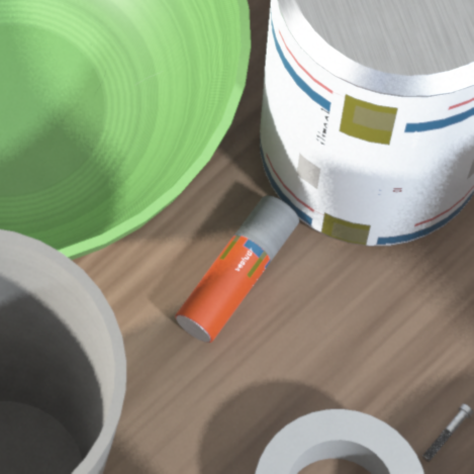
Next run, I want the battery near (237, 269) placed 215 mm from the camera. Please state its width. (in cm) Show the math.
Distance: about 57.2 cm
Edge pixels: (219, 255), (255, 281)
Span in pixels = sqrt((255 - 219)^2 + (281 - 255)^2) = 44 px
Focal length: about 1820 px
True span = distance * span in pixels / focal length = 57.2 * 44 / 1820 = 1.4 cm
